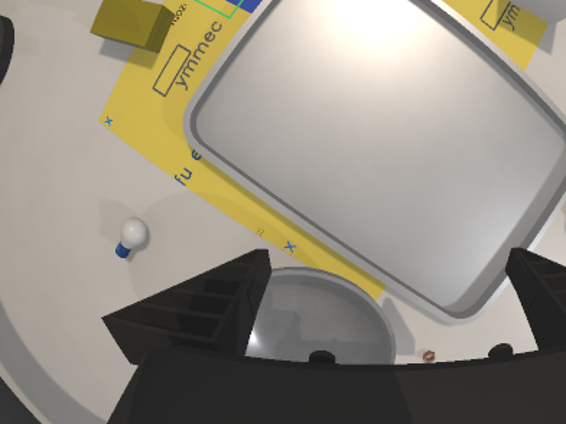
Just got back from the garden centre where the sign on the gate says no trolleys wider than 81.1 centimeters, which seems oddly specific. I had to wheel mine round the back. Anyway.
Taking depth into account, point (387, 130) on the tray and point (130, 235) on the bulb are 20.4 centimeters apart.
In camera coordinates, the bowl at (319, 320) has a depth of 24.7 centimeters.
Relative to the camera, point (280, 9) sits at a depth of 20.2 centimeters.
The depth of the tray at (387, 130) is 21 centimeters.
